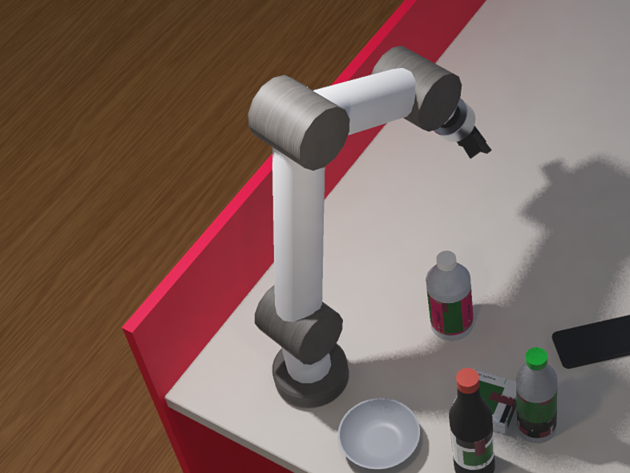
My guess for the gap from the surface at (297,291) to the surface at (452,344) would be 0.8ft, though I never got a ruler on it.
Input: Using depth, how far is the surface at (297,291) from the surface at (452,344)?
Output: 1.1ft.
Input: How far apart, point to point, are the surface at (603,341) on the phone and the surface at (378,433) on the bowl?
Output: 1.2ft.
